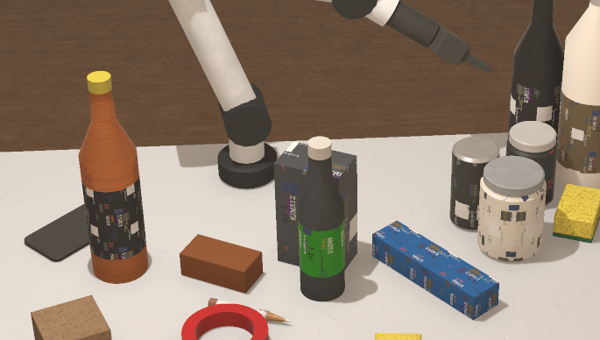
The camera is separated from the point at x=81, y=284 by 197 centimeters.
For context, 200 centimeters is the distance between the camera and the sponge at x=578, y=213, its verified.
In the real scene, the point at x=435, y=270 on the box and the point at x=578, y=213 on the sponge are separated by 24 centimeters, point to point.
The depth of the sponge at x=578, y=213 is 200 centimeters.
